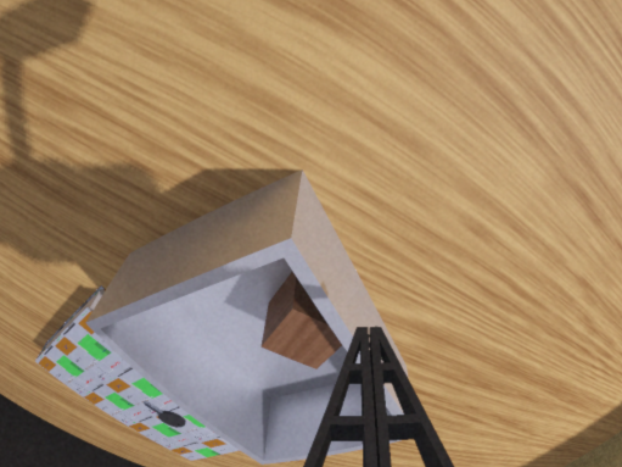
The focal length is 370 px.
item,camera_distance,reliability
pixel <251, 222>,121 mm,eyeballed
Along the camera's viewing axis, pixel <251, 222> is 165 mm out.
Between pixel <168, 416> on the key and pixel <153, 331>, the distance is 138 mm.
